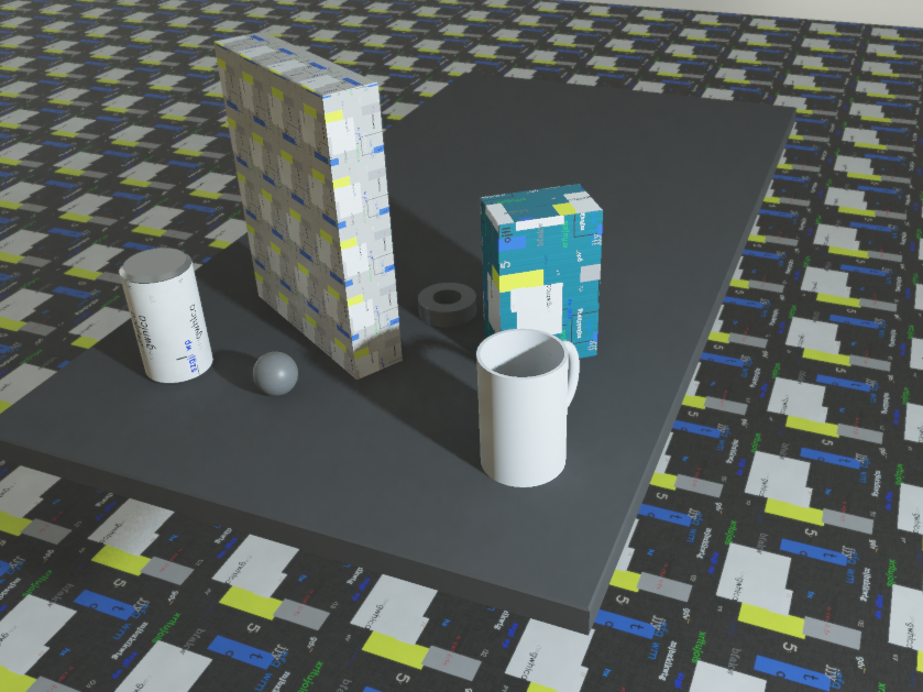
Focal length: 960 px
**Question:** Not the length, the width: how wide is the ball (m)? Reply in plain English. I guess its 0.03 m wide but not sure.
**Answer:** I'd say 0.041 m.

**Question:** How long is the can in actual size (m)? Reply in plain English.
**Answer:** About 0.133 m.

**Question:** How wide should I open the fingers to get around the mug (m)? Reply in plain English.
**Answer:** It's about 0.071 m across.

